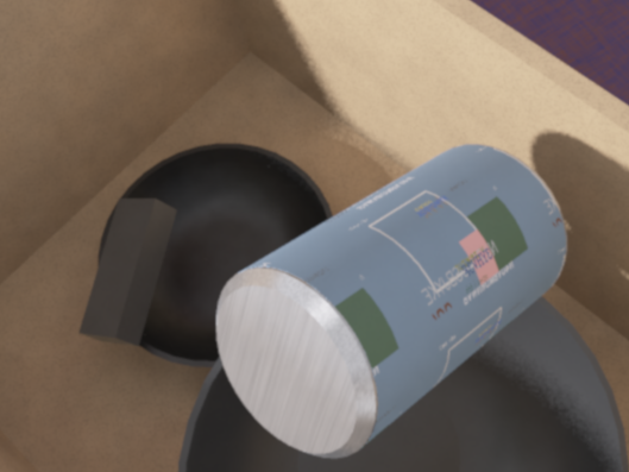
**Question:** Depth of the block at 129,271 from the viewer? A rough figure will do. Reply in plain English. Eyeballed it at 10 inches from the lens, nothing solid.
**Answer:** About 19 inches from the camera.

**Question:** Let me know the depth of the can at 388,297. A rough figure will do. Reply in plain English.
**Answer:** I'd say 12 inches.

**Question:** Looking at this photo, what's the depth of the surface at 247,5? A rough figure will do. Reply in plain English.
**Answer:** Looks like 21 inches.

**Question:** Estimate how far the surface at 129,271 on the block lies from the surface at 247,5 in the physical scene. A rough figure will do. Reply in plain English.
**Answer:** Roughly 6 inches in a straight line.

